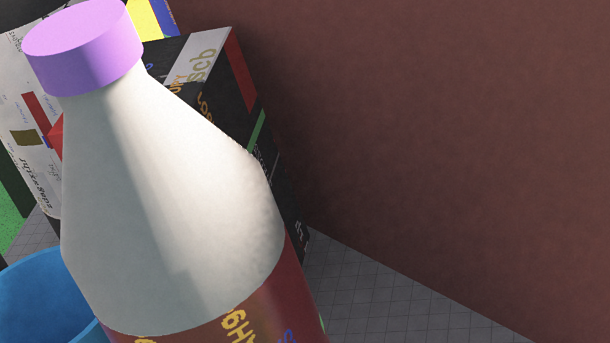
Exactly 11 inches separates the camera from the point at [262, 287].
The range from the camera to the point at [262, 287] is 11 inches.
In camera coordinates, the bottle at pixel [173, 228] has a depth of 10 inches.
